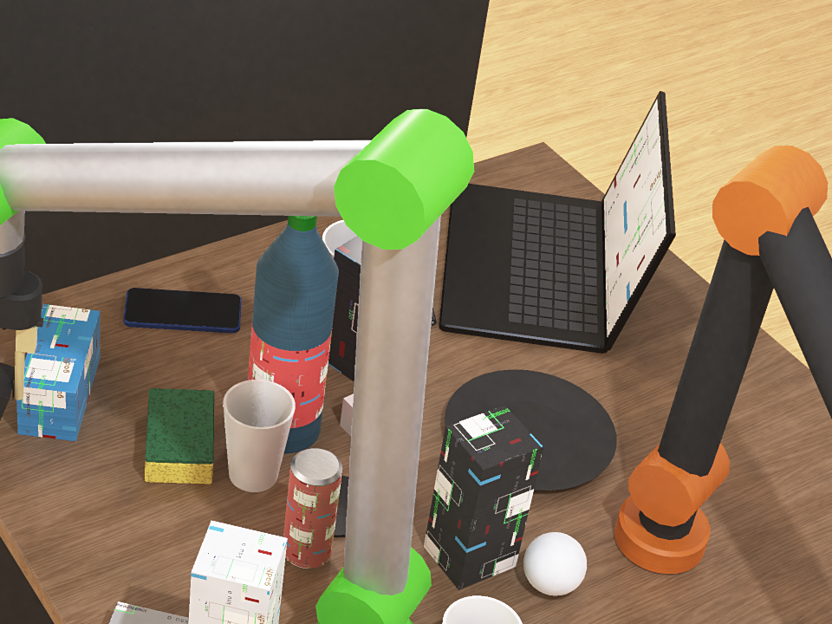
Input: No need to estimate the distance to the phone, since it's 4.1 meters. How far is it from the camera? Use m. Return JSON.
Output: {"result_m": 4.1}
